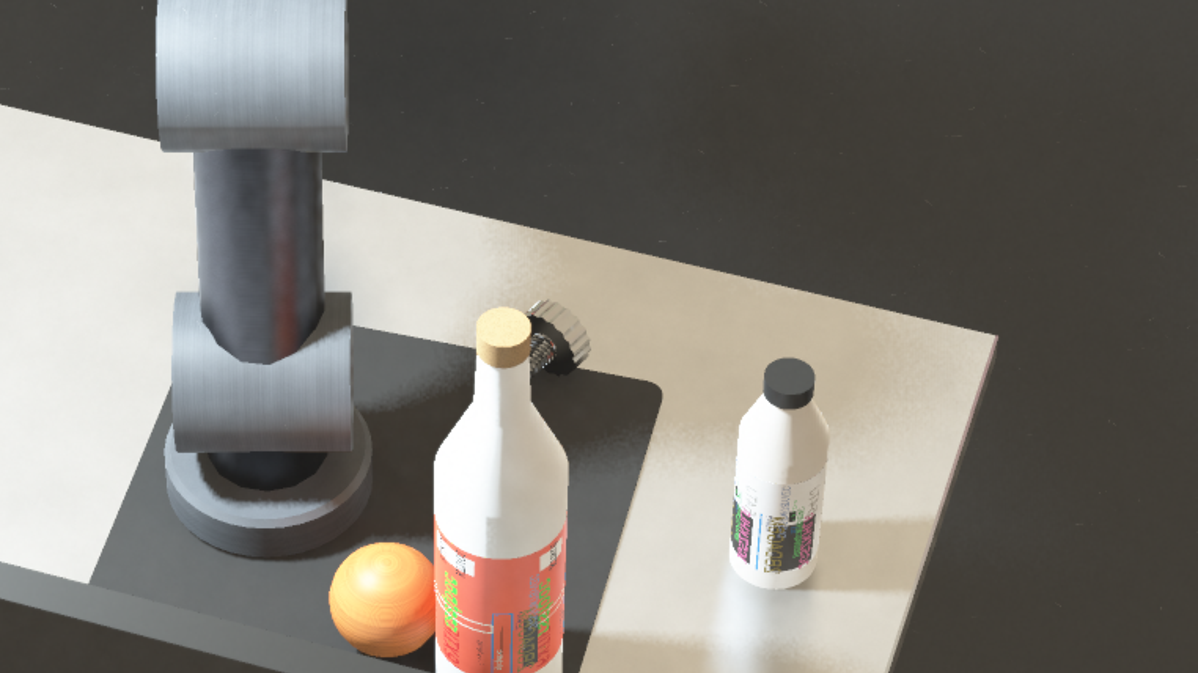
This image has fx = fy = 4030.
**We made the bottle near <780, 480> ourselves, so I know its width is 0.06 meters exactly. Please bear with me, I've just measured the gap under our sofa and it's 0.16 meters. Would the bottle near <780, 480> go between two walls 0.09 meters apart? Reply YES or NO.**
YES

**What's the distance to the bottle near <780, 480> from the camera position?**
around 2.7 meters

